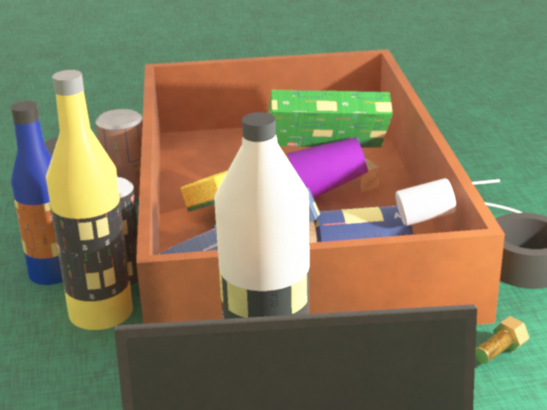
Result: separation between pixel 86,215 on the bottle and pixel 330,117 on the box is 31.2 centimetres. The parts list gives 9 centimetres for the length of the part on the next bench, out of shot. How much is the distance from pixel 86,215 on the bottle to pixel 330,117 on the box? 31.2 centimetres
